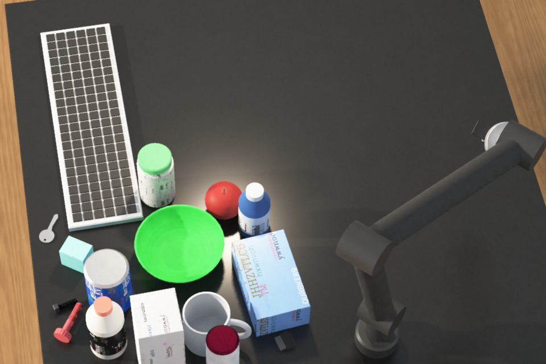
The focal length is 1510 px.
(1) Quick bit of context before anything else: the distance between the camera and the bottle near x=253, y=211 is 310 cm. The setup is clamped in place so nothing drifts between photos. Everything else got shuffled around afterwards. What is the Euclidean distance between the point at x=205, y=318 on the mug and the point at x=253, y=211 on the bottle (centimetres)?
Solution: 24
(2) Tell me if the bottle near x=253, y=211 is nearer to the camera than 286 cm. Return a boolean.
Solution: false
